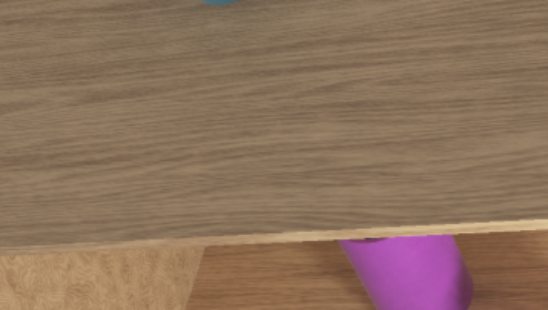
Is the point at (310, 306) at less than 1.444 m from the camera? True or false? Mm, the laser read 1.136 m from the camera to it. True
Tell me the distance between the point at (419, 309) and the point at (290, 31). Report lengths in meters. Straight line: 0.291 m.
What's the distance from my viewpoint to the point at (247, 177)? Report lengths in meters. 0.78 m.
